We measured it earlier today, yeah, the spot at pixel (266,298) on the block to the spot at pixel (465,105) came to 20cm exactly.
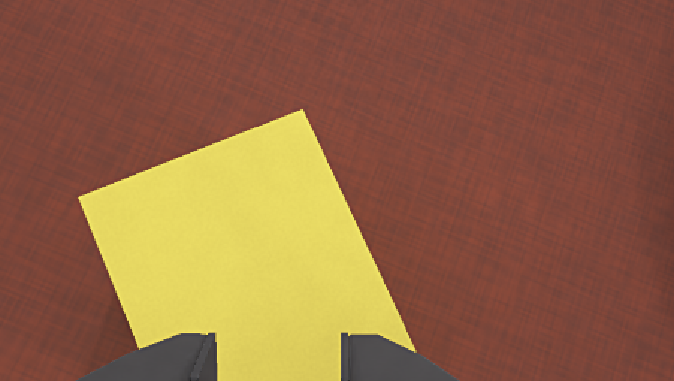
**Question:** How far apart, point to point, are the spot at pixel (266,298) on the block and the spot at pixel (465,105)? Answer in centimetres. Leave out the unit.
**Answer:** 20

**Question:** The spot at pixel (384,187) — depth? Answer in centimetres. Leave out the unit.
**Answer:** 39.4

